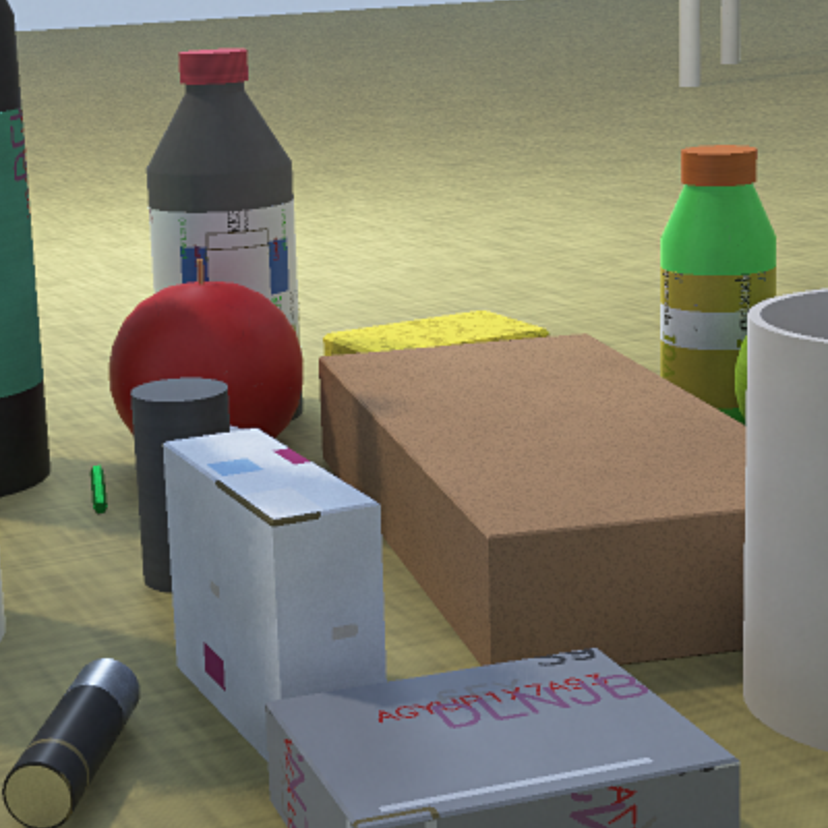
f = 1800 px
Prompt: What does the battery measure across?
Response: 0.7 in

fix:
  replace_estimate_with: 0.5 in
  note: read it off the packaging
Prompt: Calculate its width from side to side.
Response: 0.5 in

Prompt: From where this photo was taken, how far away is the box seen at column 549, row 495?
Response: 15.6 in

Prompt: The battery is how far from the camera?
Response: 13 in

